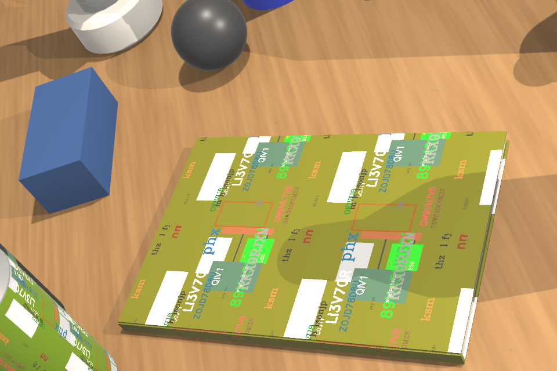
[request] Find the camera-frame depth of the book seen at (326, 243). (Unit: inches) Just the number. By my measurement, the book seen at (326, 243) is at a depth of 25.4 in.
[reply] 25.4
